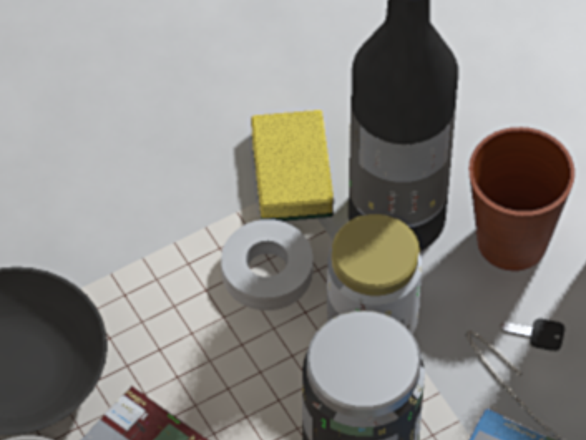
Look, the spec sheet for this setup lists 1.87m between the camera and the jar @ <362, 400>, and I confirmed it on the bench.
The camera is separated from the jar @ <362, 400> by 1.87m.
